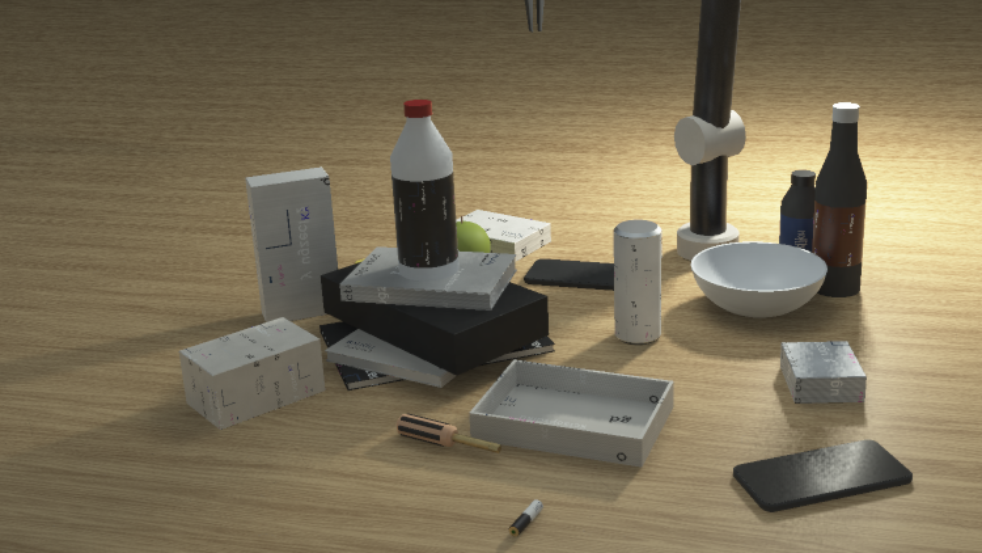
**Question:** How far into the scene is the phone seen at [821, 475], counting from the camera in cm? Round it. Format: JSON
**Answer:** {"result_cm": 105}

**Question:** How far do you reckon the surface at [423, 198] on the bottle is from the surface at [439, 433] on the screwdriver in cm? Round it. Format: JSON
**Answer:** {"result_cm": 27}

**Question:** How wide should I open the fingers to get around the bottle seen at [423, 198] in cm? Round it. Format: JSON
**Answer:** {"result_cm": 6}

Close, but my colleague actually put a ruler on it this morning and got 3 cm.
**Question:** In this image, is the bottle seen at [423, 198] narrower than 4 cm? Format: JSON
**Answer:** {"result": true}

